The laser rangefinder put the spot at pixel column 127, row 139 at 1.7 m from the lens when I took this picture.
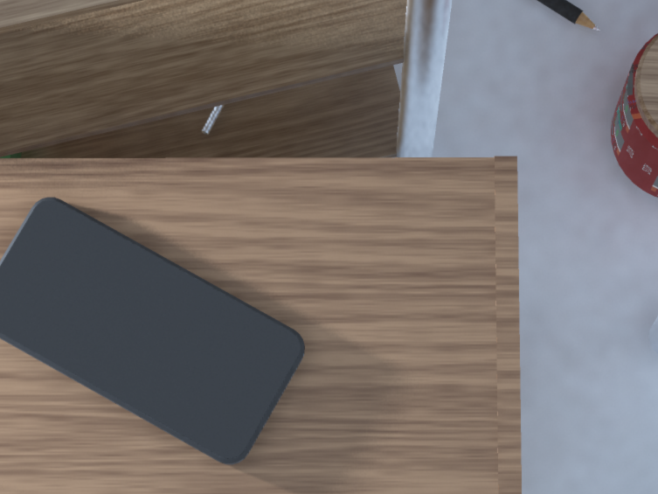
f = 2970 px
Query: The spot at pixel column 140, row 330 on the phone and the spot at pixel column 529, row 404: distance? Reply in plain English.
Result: Straight-line distance, the spot at pixel column 140, row 330 on the phone to the spot at pixel column 529, row 404: 0.38 m.
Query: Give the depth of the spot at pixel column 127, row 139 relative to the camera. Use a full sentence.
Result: Seen from the camera, the spot at pixel column 127, row 139 lies at a depth of 1.7 m.
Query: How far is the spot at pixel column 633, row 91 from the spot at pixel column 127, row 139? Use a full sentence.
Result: The segment joining the spot at pixel column 633, row 91 and the spot at pixel column 127, row 139 has a length of 0.3 m.
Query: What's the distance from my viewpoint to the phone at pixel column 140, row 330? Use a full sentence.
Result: Along the camera's viewing axis, the phone at pixel column 140, row 330 is 1.36 m out.
